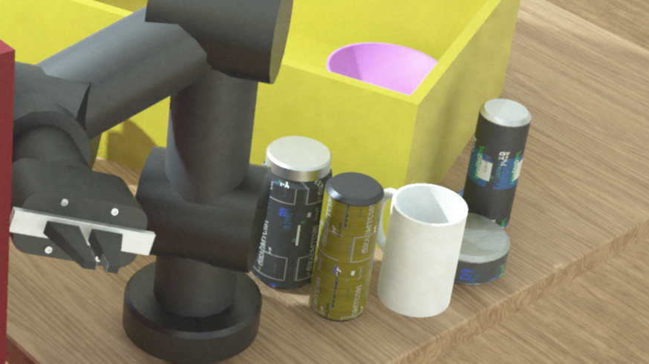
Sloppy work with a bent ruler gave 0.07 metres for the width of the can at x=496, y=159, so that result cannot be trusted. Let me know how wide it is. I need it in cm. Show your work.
Depth ≈ 146.7 cm
Opposite edges: (470, 156), (519, 167)
Size in the image = √((519 − 470)² + (167 − 156)²) = 50 px
Focal length ≈ 1450 px
Actual size = depth × size in the image ÷ focal length = 146.7 × 50 ÷ 1450 = 5.1 cm
